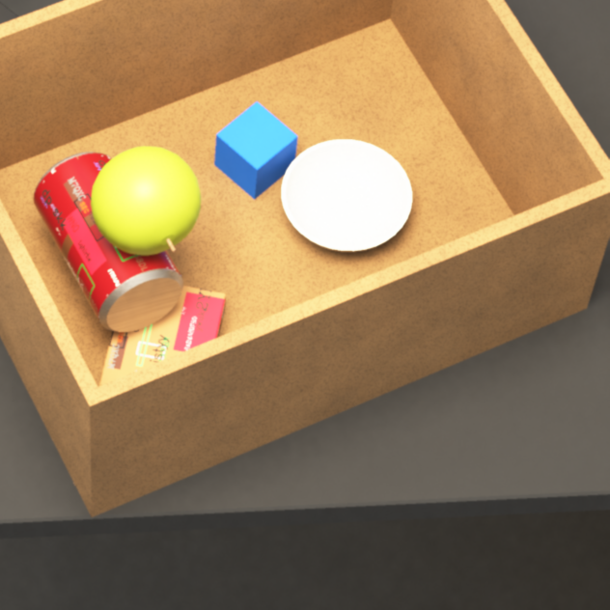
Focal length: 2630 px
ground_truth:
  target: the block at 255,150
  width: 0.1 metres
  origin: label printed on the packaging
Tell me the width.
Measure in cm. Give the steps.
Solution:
Actual span = 10.0 cm, as given
There's nothing to calculate: the width is 10.0 cm.
